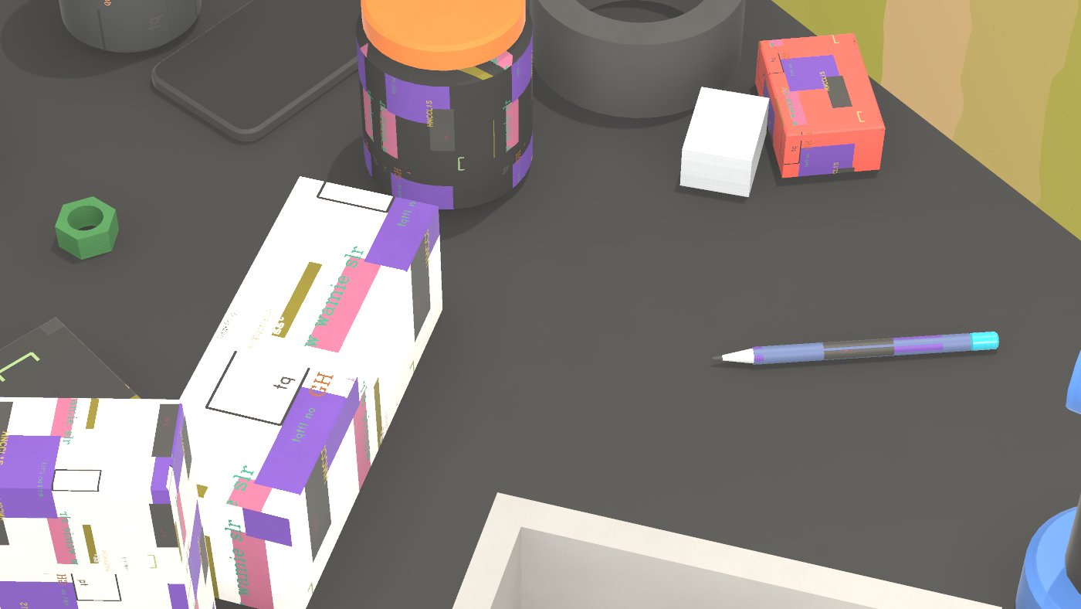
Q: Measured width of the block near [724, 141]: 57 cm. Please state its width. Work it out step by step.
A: 57 cm can't be right, so I'll go by the picture.
Distance: about 118.2 cm
Endpoints: (687, 135), (761, 148)
Size in pixels = sqrt((761 - 687)^2 + (148 - 135)^2) = 75 px
Focal length: about 2450 px
Actual size = distance * size in pixels / focal length = 118.2 * 75 / 2450 = 3.6 cm
